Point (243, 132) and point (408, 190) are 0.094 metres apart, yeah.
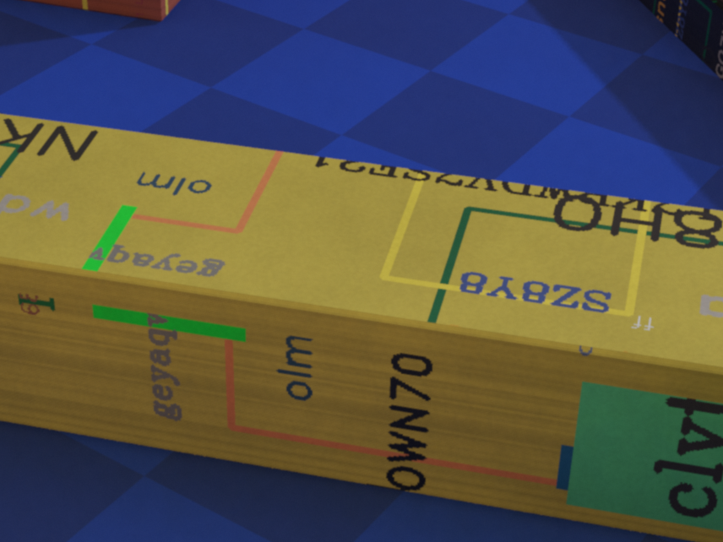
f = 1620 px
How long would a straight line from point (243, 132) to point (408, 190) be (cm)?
9.4 cm

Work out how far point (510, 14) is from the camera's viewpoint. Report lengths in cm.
41.7 cm

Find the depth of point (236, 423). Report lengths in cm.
27 cm

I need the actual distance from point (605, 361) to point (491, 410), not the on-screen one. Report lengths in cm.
2.1 cm

